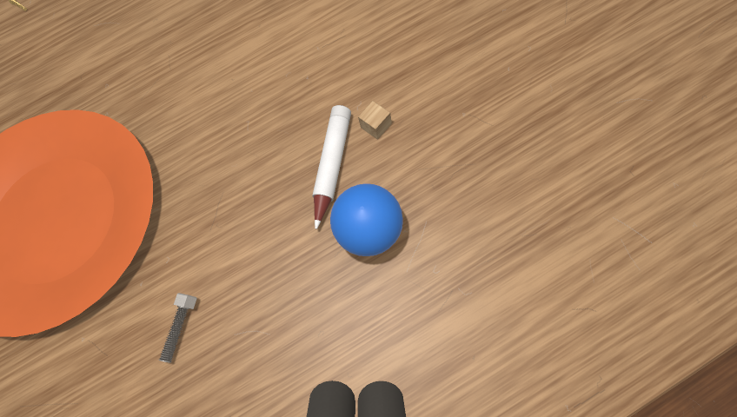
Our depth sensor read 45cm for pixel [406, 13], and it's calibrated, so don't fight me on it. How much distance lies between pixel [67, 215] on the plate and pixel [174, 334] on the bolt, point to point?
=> 16cm
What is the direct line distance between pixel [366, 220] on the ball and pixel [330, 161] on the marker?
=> 8cm
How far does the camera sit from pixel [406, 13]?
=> 45cm
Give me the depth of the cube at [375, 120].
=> 39cm
